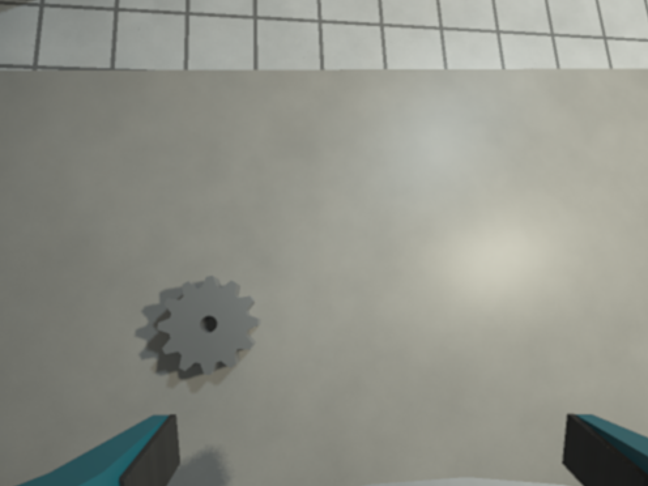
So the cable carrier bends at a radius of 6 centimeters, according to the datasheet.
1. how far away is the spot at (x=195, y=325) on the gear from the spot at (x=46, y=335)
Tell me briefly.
They're about 8.4 centimeters apart.
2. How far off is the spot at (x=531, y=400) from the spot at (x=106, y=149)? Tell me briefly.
30.1 centimeters
